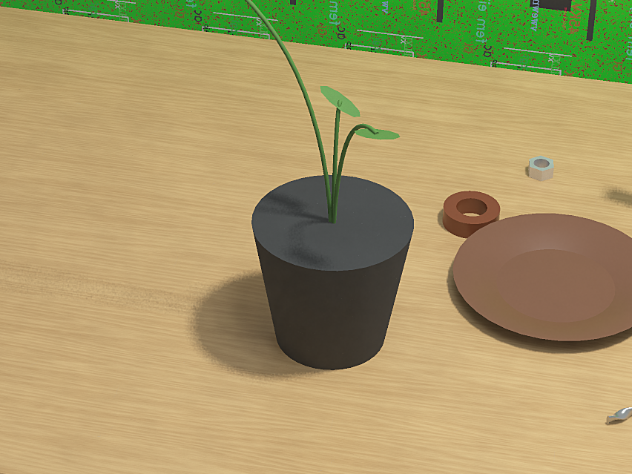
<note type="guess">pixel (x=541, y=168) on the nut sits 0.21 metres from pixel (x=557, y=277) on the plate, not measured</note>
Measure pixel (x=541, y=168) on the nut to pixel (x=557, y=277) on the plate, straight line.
They're about 0.18 metres apart.
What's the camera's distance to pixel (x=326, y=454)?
Close to 1.66 metres.
